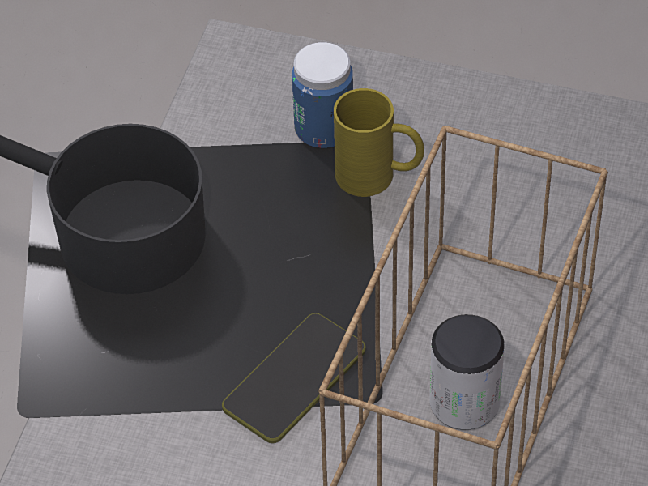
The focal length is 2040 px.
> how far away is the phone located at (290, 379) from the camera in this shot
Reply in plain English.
217 cm from the camera.
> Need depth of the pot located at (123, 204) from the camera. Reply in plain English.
Estimated at 233 cm.
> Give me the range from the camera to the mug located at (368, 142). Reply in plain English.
Approximately 226 cm.
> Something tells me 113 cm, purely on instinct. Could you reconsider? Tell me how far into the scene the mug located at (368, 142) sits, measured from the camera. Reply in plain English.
I'd say 226 cm.
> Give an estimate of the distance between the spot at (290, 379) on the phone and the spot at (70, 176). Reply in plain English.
About 35 cm.
